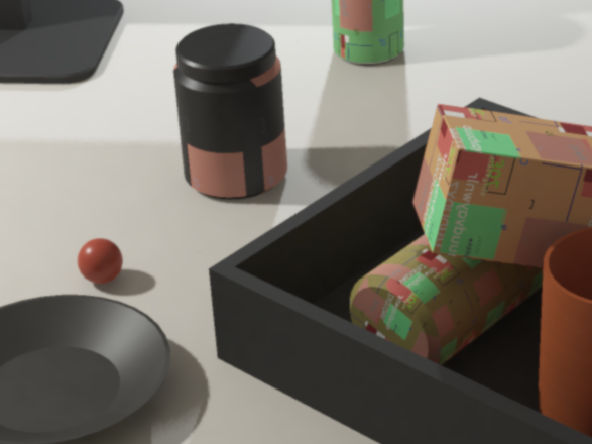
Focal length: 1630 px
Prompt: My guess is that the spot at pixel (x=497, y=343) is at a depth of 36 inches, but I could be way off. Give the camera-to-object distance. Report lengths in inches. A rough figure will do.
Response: 44 inches.

